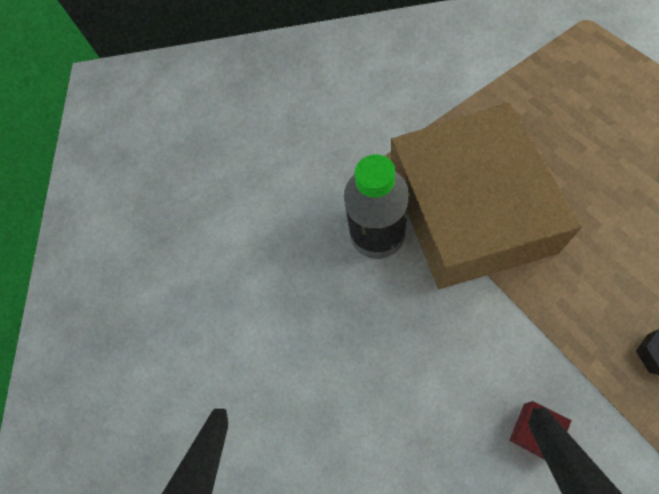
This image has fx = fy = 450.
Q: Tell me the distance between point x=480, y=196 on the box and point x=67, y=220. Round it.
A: It comes to 42 cm.
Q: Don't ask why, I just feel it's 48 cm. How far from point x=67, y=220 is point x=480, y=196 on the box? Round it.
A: It comes to 42 cm.
